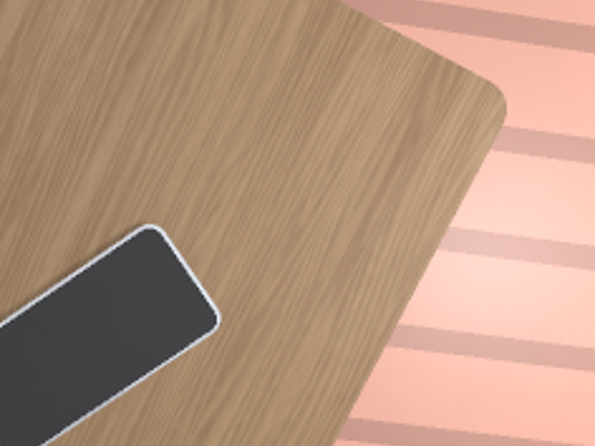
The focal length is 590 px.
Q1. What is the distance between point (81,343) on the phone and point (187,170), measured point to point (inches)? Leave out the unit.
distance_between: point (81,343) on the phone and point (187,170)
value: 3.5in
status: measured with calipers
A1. 3.5

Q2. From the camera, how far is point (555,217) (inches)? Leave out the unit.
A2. 11.3

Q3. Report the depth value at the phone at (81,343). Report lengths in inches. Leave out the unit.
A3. 9.5

